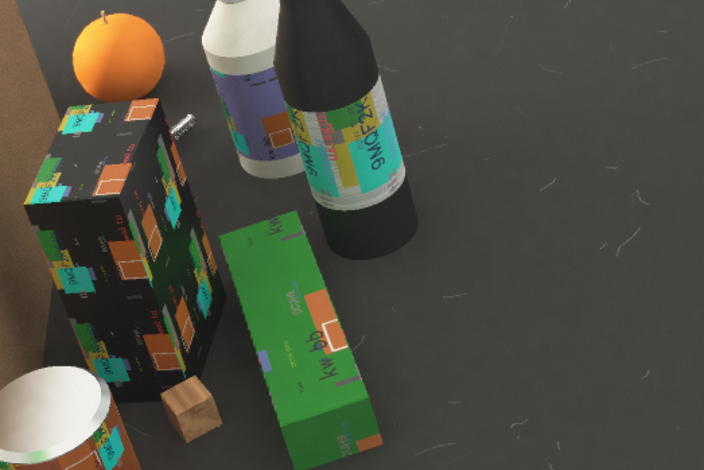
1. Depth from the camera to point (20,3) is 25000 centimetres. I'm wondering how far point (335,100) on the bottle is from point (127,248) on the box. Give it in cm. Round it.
Around 16 centimetres.
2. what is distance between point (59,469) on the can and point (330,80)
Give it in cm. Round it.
Somewhere around 30 centimetres.
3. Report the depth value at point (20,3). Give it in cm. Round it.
It looks closer to 170 centimetres, so I'd double-check that 25000 centimetres.
